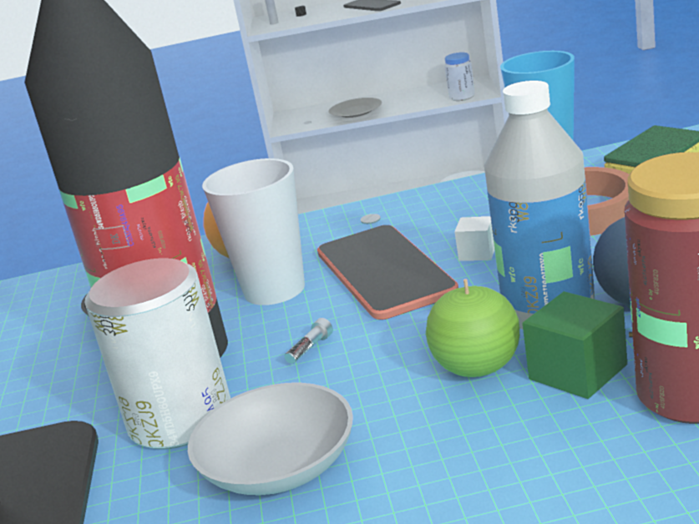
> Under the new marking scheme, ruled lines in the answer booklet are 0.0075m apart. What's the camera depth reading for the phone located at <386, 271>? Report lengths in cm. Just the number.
84.5
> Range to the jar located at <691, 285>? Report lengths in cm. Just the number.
56.3
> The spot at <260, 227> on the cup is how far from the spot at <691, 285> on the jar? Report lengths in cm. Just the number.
35.8
